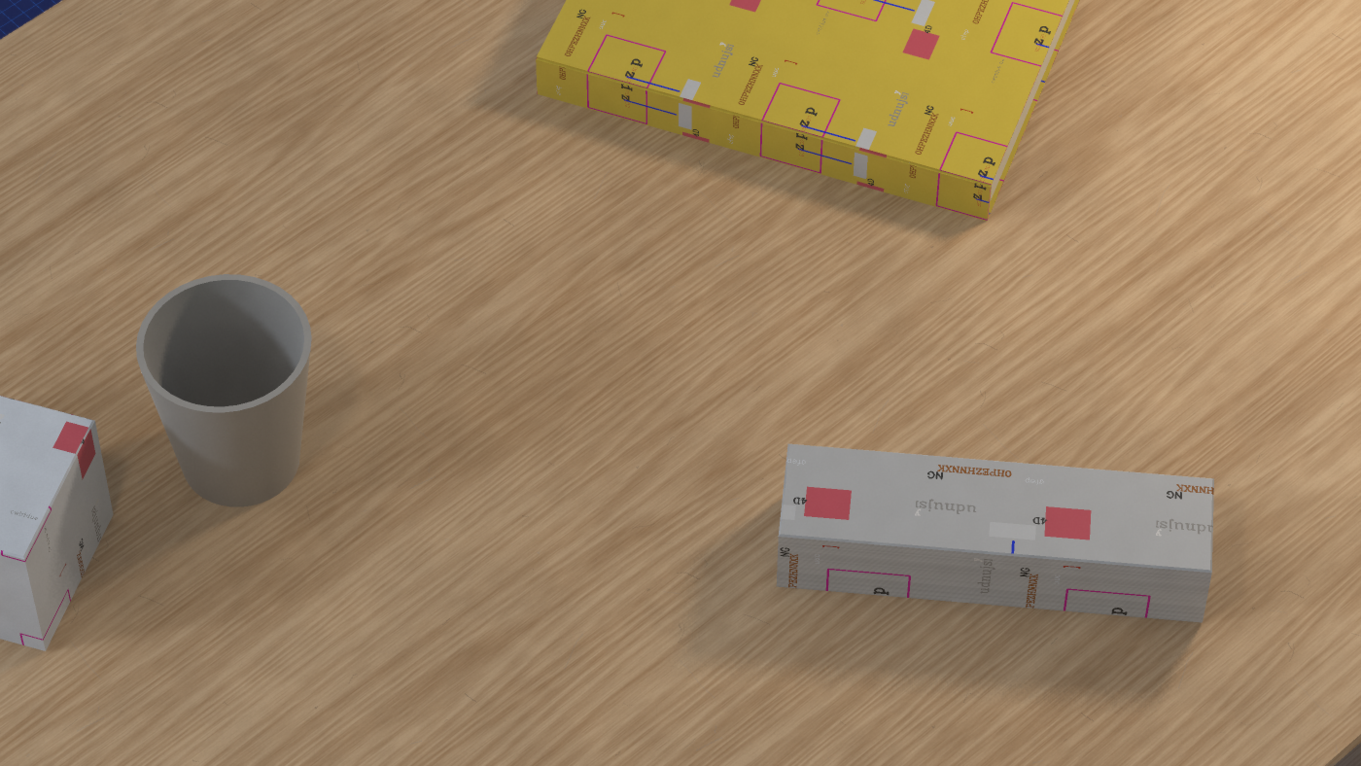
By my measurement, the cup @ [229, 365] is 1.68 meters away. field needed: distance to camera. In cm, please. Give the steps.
Distance from the camera = 168.0 cm (as stated)
There's nothing to calculate: the depth is 168.0 cm.
